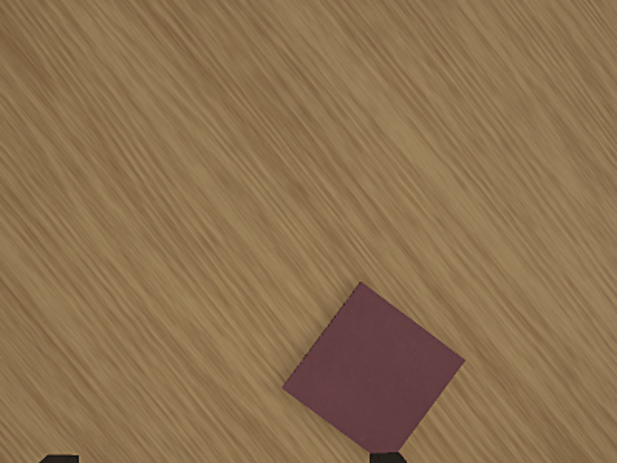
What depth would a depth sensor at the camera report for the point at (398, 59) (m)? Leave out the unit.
0.23

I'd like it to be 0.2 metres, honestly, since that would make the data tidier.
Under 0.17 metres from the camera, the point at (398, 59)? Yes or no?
No

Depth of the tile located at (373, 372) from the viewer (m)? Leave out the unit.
0.22

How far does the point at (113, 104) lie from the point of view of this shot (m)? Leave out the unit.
0.22

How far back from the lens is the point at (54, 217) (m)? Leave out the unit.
0.21

